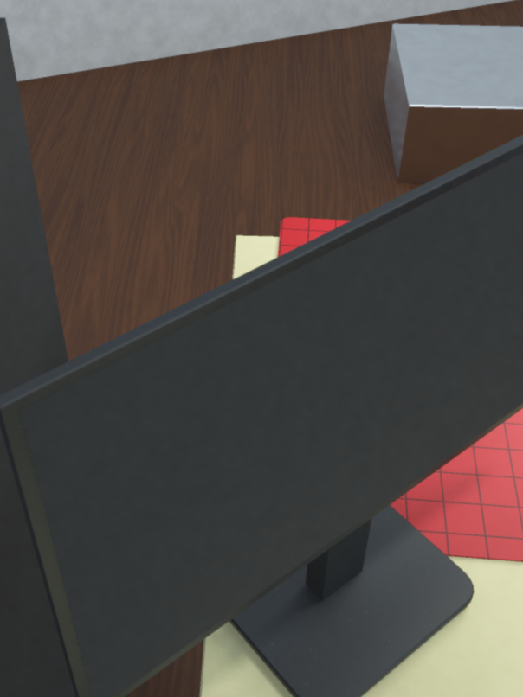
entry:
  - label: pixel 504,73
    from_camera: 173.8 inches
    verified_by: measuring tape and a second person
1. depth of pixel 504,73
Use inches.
173.8
